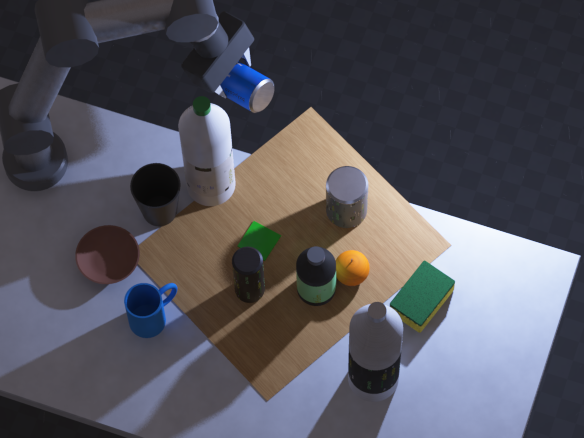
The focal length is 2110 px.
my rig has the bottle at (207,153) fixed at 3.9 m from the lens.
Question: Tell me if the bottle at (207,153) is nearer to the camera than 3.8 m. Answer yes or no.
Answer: No.

